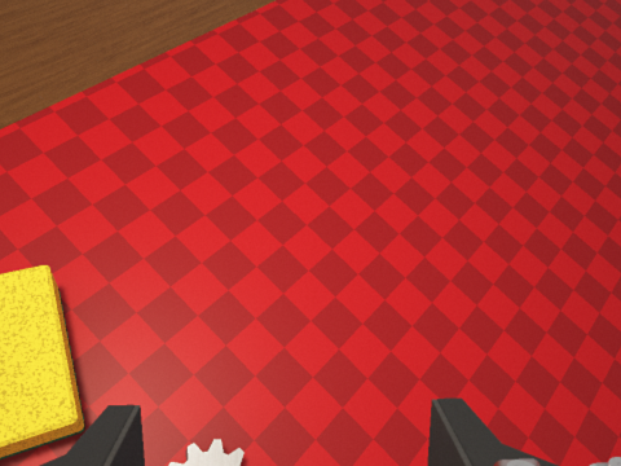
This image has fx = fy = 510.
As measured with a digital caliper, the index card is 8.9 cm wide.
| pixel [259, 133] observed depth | 42.9 cm |
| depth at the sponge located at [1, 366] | 26.4 cm |
